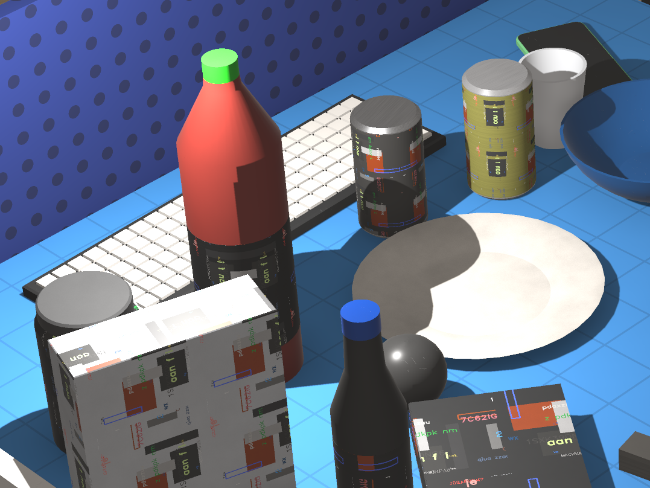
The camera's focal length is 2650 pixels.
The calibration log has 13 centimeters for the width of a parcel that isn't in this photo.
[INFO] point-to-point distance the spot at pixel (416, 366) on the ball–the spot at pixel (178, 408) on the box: 24 centimeters
